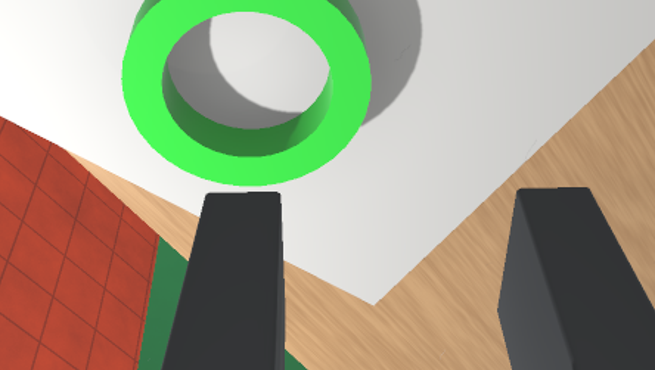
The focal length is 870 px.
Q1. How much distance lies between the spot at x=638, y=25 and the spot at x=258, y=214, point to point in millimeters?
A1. 354 mm

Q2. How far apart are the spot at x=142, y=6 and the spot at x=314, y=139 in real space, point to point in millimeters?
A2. 98 mm

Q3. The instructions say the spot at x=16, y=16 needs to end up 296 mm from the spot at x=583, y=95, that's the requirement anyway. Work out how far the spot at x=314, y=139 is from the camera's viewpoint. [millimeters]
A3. 407 mm

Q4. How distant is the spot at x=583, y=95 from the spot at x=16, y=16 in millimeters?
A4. 270 mm

